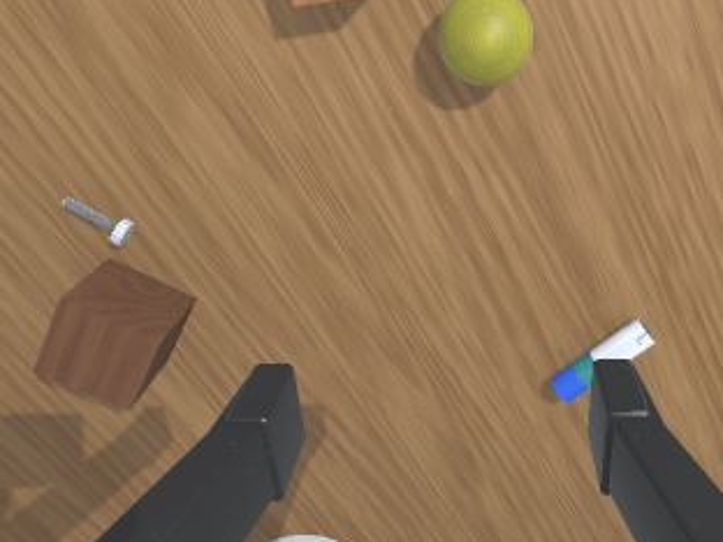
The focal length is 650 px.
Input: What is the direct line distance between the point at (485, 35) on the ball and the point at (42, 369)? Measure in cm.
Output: ~27.7 cm.
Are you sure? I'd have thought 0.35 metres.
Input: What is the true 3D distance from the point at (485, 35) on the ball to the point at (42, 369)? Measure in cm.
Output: ~27.7 cm.
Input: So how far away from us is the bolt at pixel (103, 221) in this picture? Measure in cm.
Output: ~37.9 cm.
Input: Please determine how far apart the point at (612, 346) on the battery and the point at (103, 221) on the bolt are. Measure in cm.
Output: ~28.5 cm.
